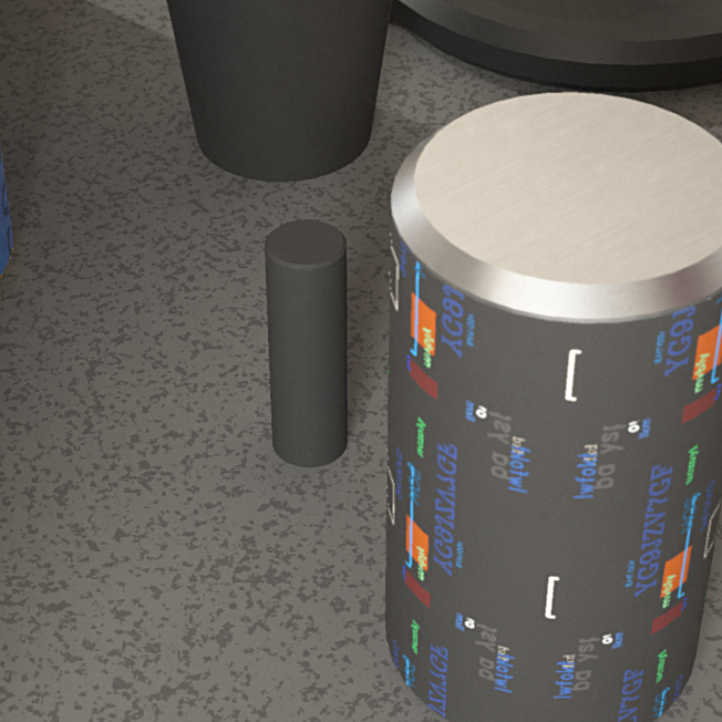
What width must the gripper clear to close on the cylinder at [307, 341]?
about 1.8 cm

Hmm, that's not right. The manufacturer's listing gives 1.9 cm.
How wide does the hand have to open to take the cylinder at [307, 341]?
1.9 cm

